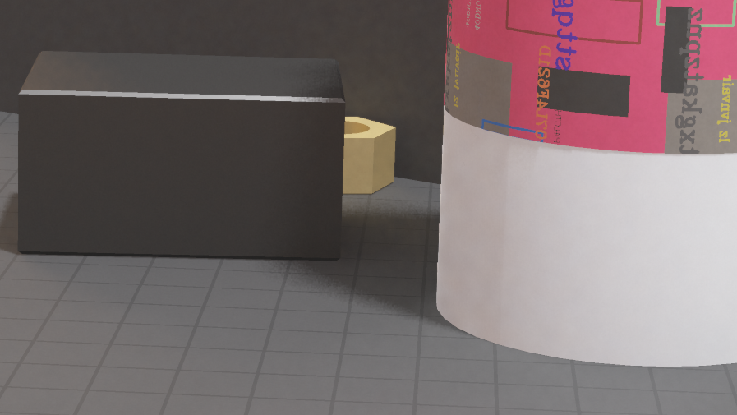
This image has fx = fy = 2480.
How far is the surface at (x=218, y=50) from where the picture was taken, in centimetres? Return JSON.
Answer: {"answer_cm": 62.5}
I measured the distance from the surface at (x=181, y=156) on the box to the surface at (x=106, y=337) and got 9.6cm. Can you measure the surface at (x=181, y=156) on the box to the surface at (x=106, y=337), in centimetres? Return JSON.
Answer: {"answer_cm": 9.6}
